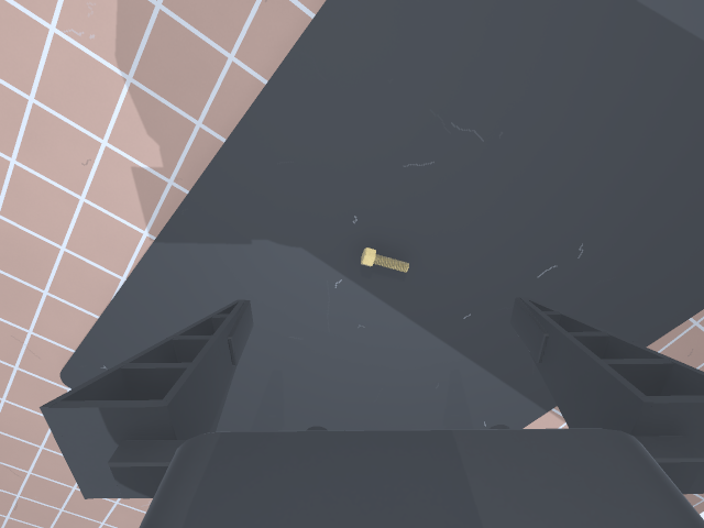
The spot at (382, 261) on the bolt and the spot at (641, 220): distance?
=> 12.3 centimetres.
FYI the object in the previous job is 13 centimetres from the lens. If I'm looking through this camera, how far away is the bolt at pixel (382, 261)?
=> 17.4 centimetres.
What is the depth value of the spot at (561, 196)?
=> 16.8 centimetres.
